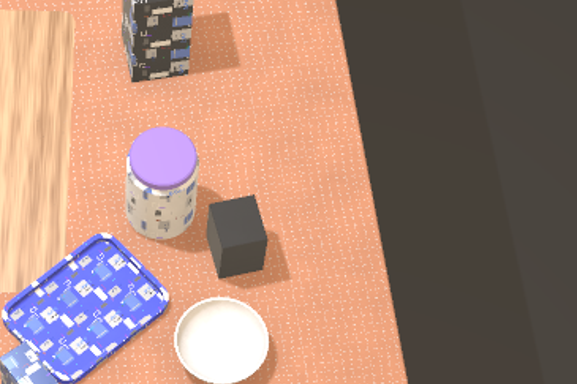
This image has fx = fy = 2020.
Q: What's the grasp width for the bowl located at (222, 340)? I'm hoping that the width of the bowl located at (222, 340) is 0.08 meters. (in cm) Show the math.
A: Depth ≈ 244.7 cm
Edge pixels: (174, 340), (267, 340)
Apparent size = 267 − 174 = 93 px
Real size = depth × apparent size / focal length = 244.7 × 93 / 2020 = 11.3 cm
